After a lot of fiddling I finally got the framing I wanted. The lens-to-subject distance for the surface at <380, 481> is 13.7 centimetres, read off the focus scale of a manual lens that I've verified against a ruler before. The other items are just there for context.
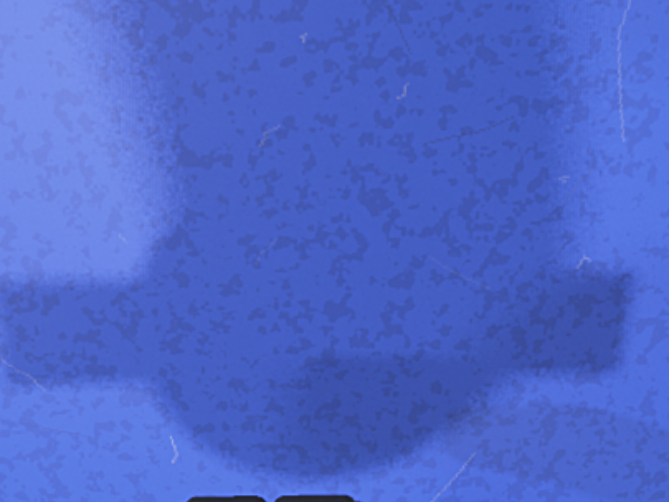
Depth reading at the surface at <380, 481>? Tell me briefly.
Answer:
Seen from the camera, the surface at <380, 481> lies at a depth of 13.7 centimetres.
